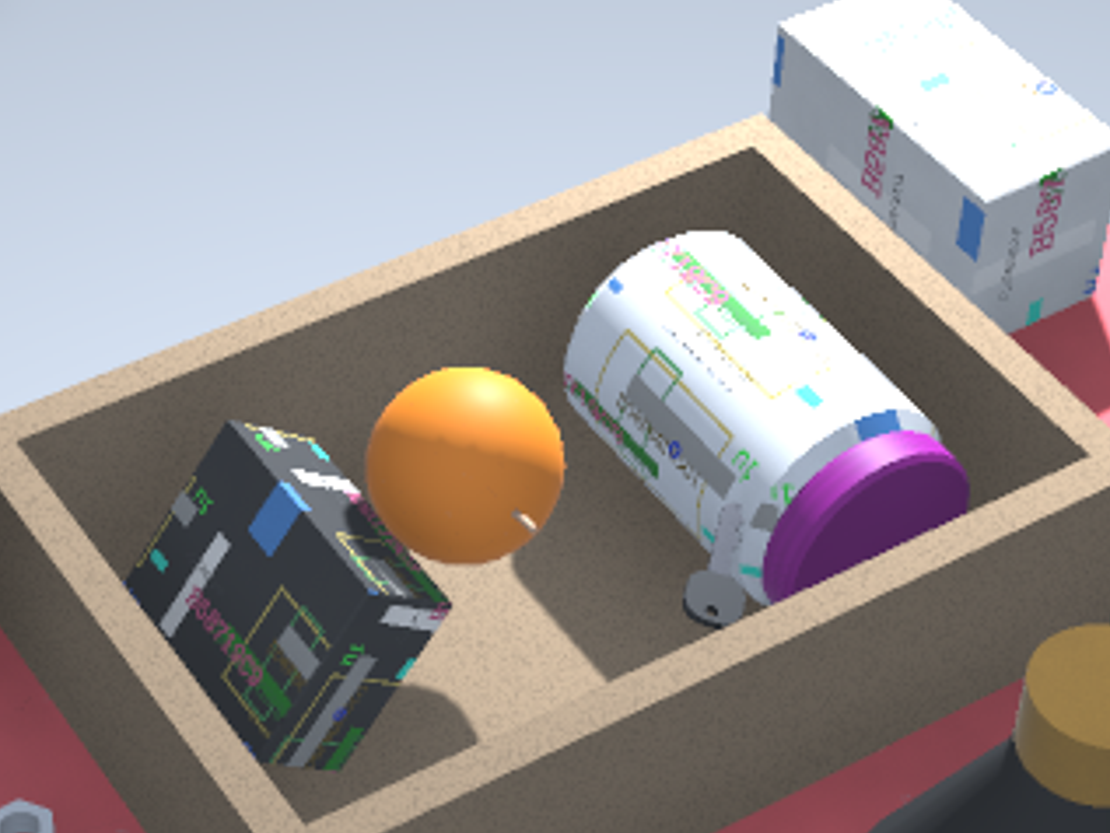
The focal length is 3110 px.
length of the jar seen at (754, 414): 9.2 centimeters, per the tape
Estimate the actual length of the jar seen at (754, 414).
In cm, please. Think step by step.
True size = 9.2 cm (from the question)
No estimate is needed, so the answer is 9.2 cm.
